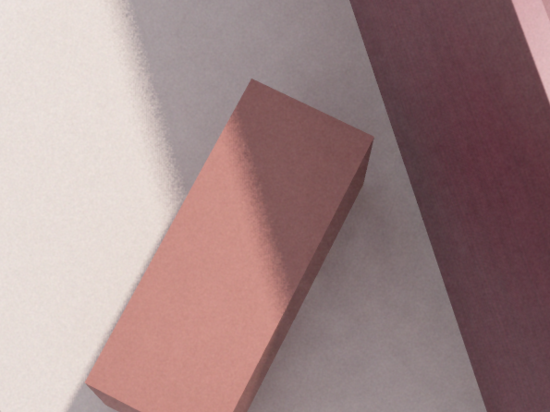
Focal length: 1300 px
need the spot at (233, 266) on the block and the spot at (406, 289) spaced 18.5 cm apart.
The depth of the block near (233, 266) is 38.1 cm.
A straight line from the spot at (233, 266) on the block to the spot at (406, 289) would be 7.4 cm long.
